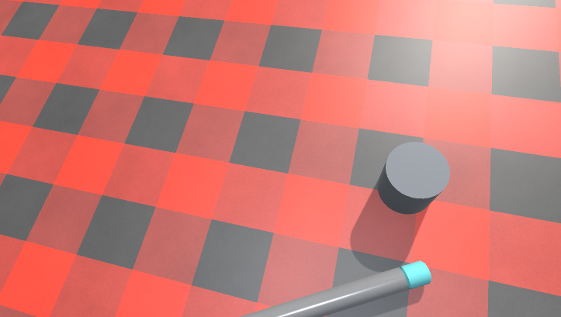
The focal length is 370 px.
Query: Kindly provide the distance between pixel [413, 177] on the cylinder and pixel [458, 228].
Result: 34 millimetres.
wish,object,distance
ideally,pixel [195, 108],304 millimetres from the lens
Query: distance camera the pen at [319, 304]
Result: 140 millimetres.
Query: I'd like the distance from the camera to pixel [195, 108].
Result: 193 millimetres.
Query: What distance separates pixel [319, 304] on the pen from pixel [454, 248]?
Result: 61 millimetres.
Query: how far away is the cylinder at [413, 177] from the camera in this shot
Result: 143 millimetres.
